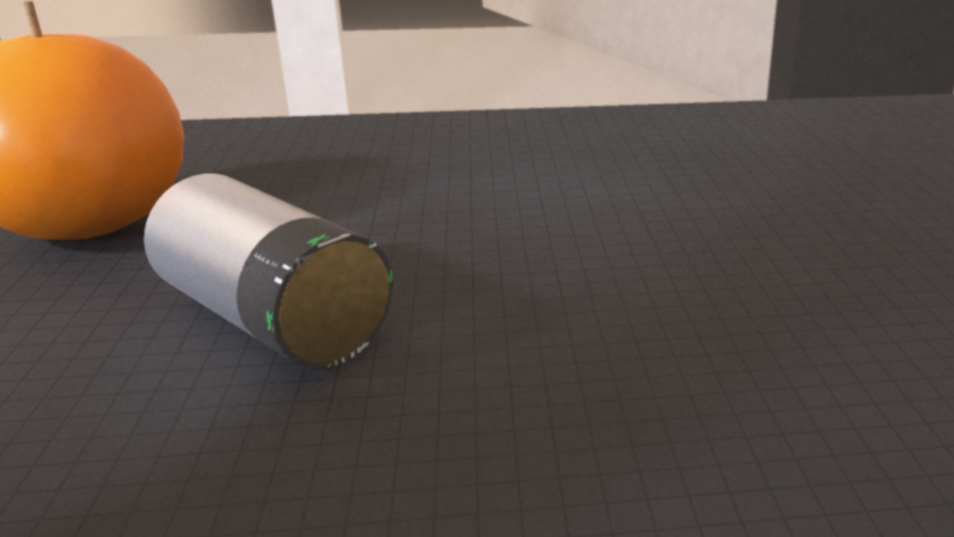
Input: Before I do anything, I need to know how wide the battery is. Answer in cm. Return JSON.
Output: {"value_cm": 3.1}
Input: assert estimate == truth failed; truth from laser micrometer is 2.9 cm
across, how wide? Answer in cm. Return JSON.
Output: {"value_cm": 2.9}
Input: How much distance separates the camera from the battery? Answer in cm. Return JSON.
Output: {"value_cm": 17.5}
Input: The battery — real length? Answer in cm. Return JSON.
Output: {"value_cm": 6.3}
